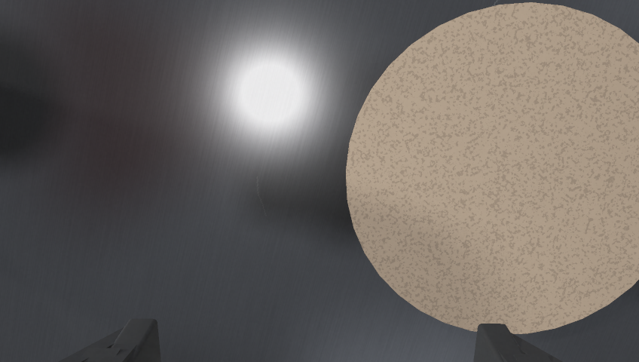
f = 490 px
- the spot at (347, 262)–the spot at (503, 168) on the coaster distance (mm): 53
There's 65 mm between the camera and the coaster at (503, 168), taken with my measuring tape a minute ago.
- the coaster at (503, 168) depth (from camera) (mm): 65
